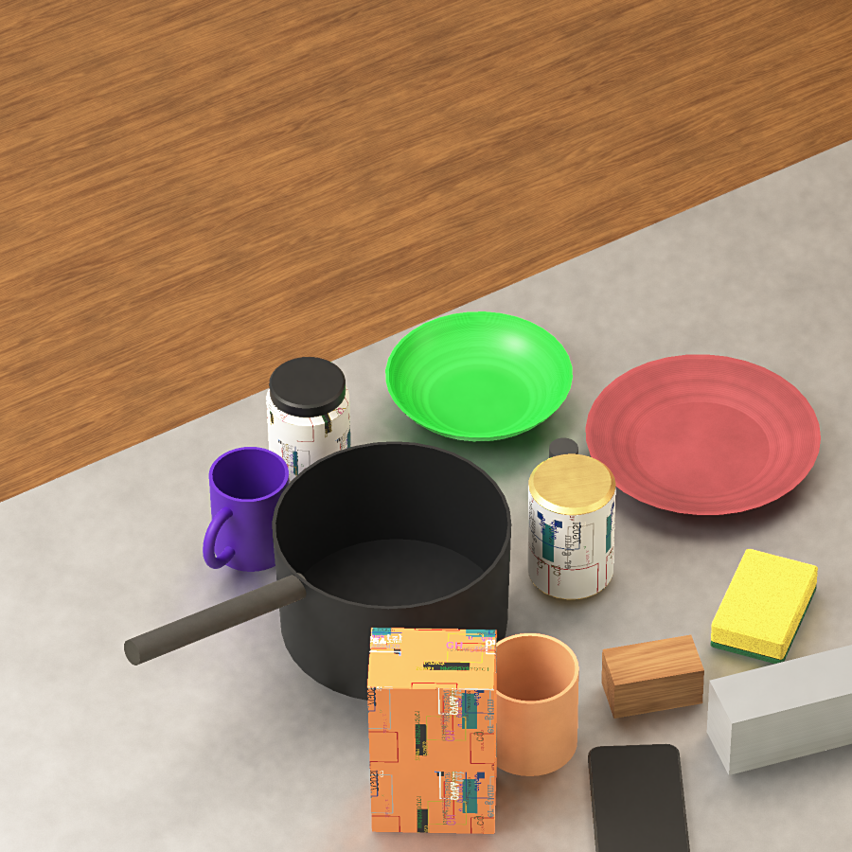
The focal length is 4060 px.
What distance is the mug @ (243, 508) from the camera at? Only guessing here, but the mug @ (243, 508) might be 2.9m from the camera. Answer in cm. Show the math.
Real size ≈ 10.6 cm
Edges: (241, 570), (252, 447)
Apparent size = √((252 − 241)² + (570 − 447)²) = 123 px
Distance from the camera = focal length × real size / apparent size = 4060 × 10.6 / 123 = 349.9 cm
